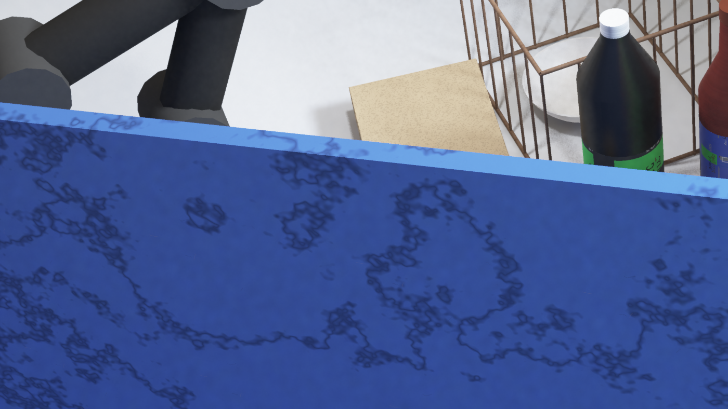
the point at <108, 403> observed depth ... 1.61m.
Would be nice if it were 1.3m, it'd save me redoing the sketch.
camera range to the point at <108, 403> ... 1.61m.
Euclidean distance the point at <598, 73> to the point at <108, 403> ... 0.6m.
